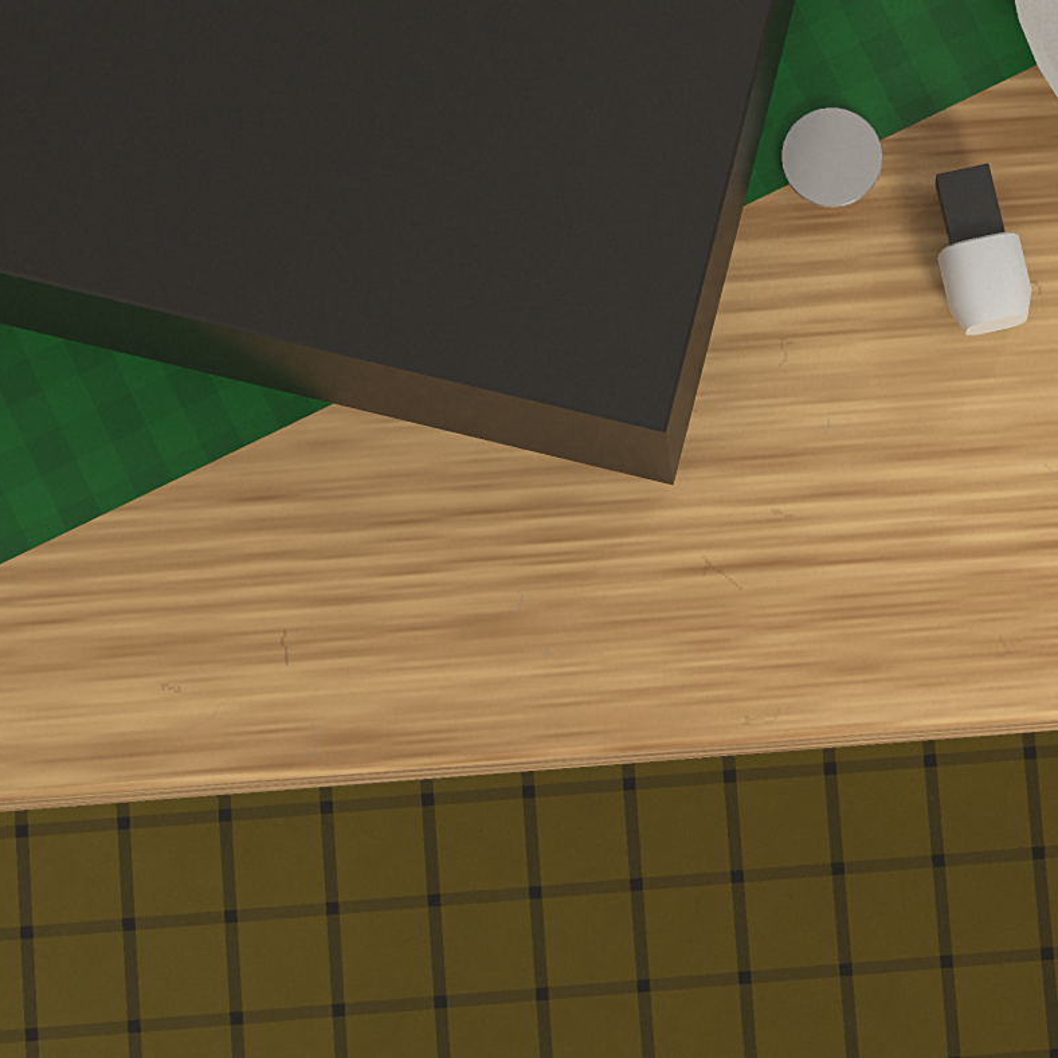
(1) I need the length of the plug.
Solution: 4 centimetres.
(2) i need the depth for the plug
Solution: 96.4 centimetres.
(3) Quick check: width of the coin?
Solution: 2.4 centimetres.
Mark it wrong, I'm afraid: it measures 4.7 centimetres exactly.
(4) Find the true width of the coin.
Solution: 4.7 centimetres.
